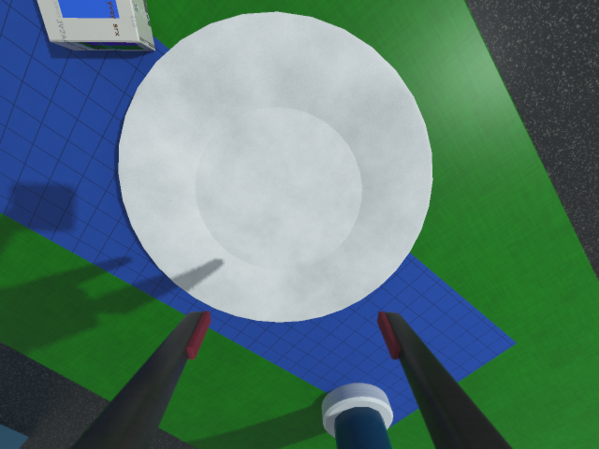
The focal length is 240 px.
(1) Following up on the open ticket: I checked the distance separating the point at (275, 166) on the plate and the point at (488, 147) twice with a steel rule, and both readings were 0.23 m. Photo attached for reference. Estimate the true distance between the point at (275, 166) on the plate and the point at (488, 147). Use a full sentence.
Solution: The 3D distance between the point at (275, 166) on the plate and the point at (488, 147) comes to 0.23 m.
